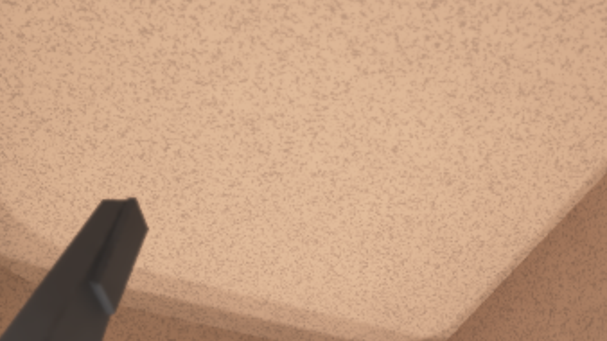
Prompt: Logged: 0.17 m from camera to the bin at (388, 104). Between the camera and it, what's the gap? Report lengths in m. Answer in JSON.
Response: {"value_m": 0.17}

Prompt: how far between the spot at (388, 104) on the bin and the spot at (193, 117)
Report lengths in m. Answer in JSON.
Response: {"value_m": 0.052}

